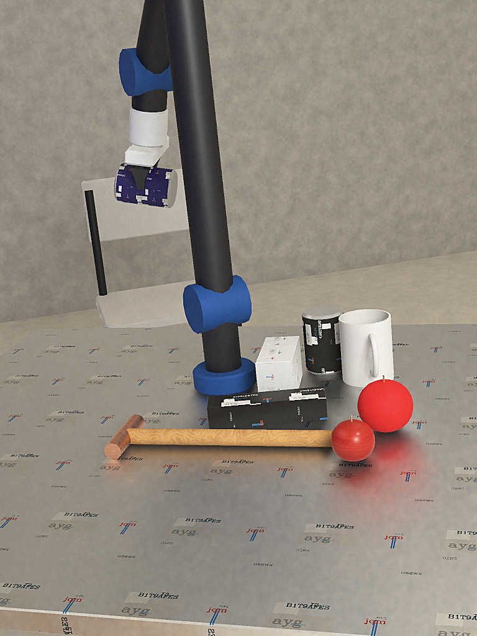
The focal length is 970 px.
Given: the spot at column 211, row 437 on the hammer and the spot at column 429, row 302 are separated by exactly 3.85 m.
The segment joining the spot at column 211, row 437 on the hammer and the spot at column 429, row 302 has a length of 3.85 m.
